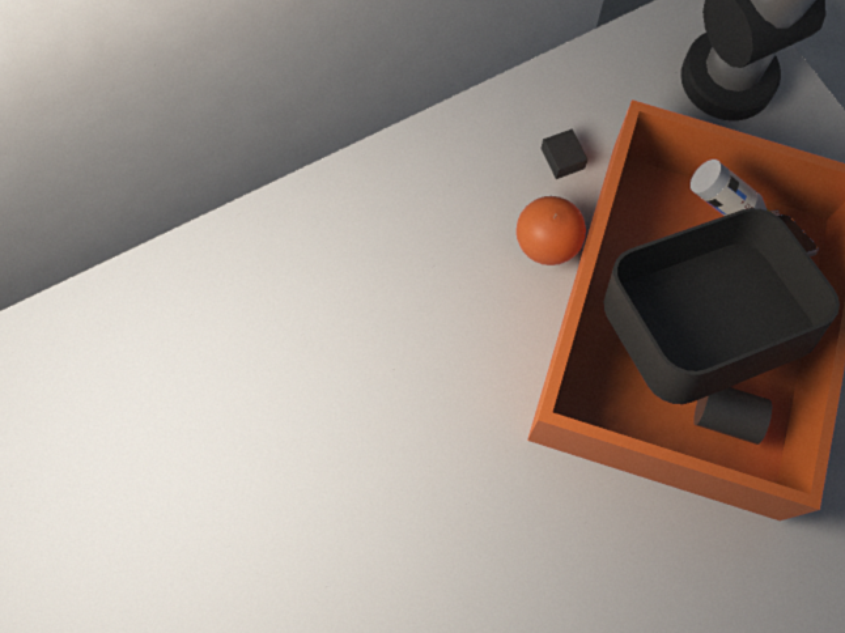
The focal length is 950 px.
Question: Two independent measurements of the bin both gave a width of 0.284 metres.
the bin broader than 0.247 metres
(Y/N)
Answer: Y

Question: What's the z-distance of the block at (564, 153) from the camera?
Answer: about 1.504 metres

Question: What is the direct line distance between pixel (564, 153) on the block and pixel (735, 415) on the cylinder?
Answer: about 0.479 metres

